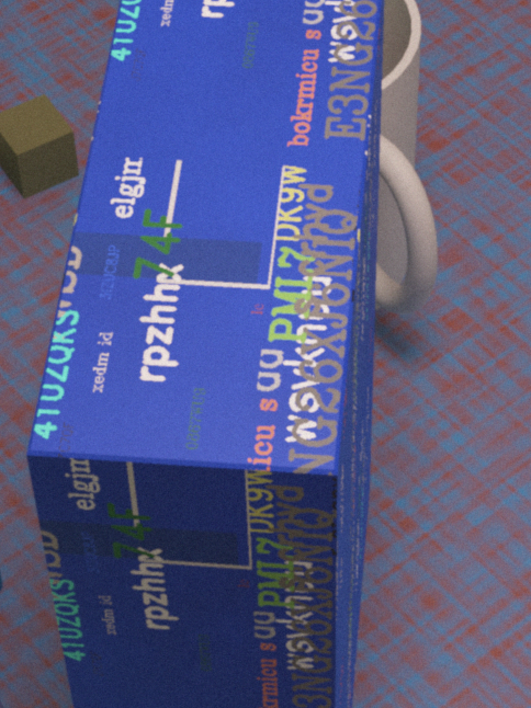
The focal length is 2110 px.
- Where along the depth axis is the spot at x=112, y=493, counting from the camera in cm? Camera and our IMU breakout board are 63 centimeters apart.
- 43.9 cm
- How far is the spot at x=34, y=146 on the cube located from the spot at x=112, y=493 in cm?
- 36.1 cm
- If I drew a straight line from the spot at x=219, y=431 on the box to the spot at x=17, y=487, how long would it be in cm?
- 28.9 cm
